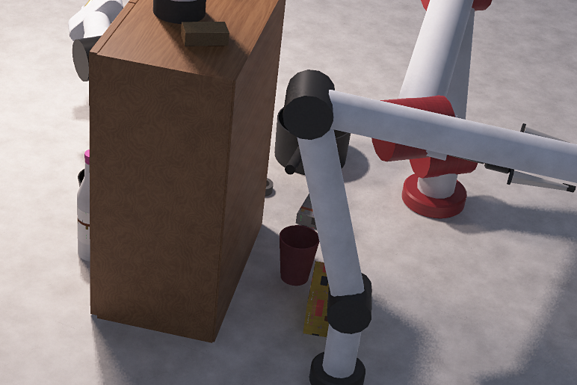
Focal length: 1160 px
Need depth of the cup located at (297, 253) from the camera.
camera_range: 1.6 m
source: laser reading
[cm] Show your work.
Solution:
Depth: about 160.0 cm, as given
There's nothing to calculate: the depth is 160.0 cm.
